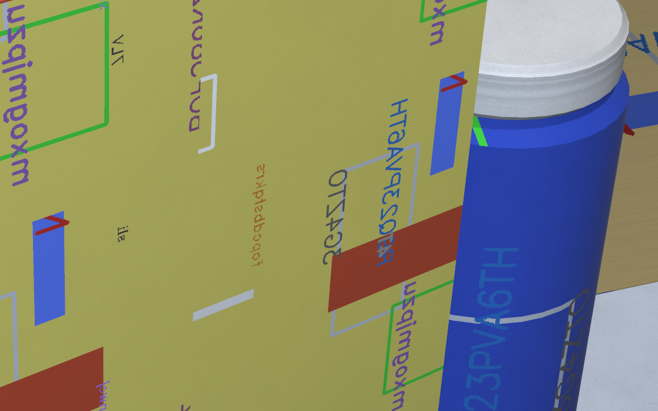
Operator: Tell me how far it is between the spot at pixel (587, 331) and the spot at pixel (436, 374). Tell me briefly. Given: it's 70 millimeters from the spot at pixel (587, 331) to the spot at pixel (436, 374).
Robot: It's 70 millimeters.
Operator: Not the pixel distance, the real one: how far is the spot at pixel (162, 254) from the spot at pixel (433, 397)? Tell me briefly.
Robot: I get 82 millimeters.
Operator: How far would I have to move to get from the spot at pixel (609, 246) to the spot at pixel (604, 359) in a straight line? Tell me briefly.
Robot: Straight line: 46 millimeters.
